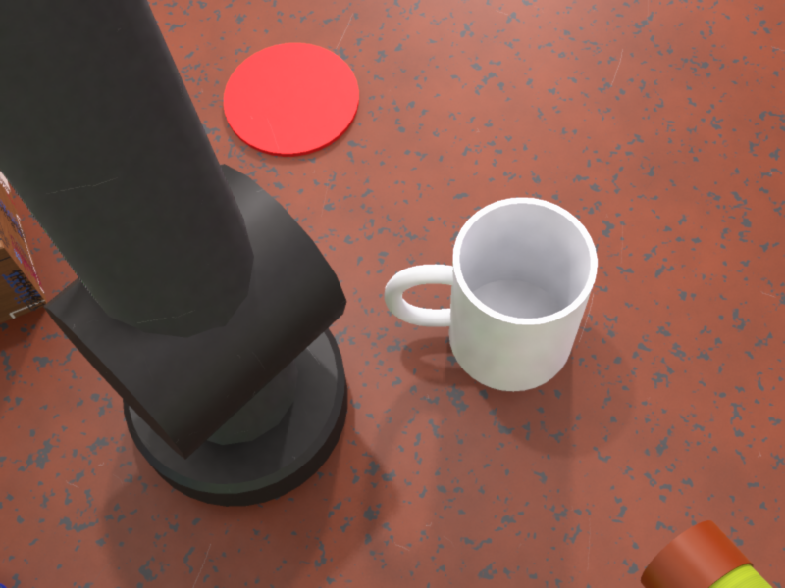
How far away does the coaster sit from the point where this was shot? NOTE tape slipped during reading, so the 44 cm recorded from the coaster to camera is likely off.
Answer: 67.9 cm
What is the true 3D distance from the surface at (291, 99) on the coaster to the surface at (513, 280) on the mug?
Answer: 19.5 cm
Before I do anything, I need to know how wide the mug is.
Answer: 8.4 cm
